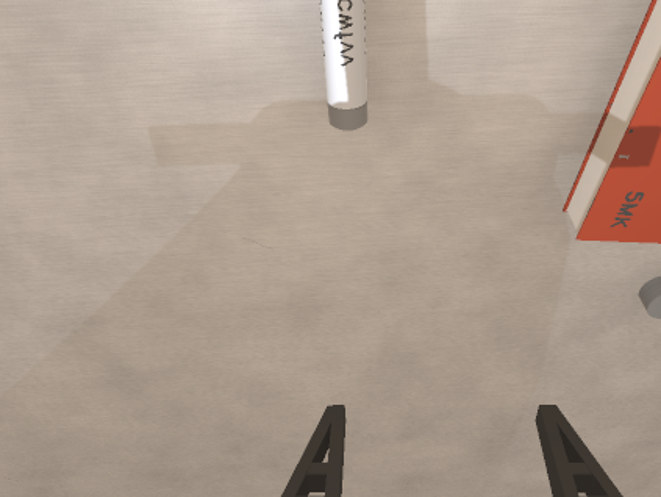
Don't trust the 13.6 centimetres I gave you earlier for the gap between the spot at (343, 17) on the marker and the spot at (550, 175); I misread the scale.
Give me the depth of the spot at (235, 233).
34.1 centimetres
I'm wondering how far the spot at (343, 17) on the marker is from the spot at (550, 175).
14.6 centimetres
